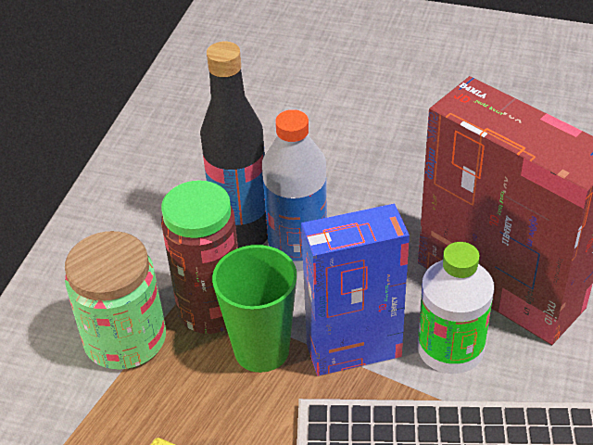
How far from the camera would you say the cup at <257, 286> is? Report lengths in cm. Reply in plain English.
The z-distance from the camera to the cup at <257, 286> is 96.7 cm.
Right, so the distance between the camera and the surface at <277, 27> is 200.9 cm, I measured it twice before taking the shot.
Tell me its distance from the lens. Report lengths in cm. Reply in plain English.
Relative to the camera, the surface at <277, 27> sits at a depth of 200.9 cm.
